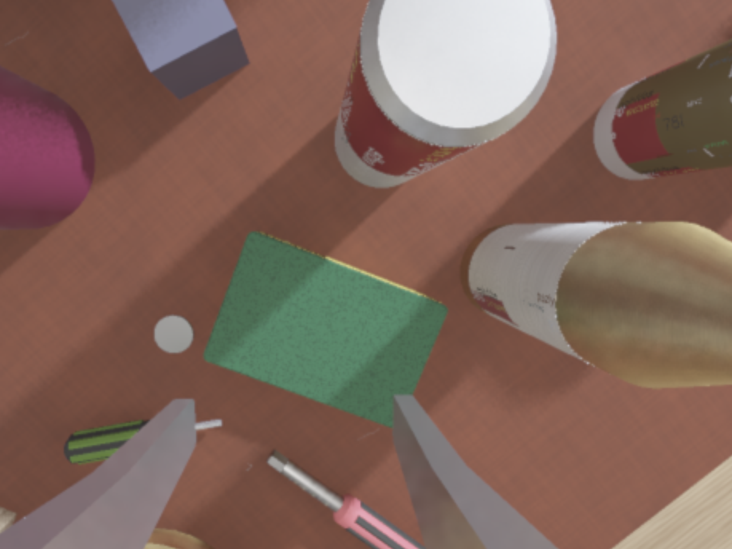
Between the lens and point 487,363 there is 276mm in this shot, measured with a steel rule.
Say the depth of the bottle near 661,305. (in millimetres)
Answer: 130mm
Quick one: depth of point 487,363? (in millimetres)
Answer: 276mm
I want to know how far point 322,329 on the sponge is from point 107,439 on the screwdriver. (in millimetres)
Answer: 139mm
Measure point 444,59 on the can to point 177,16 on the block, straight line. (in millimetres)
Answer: 142mm
